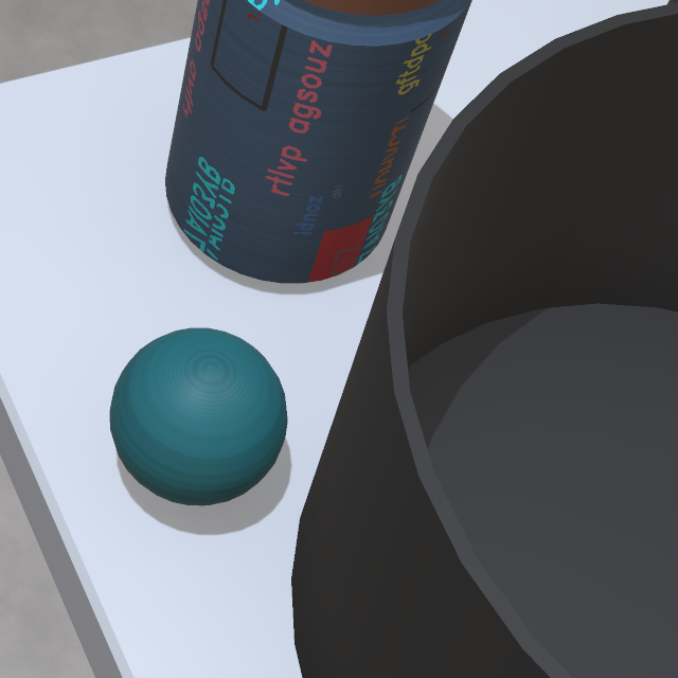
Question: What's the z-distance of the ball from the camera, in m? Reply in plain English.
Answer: About 0.381 meters.

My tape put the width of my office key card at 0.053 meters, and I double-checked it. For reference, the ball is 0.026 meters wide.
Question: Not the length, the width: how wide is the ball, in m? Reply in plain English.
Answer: 0.026 meters

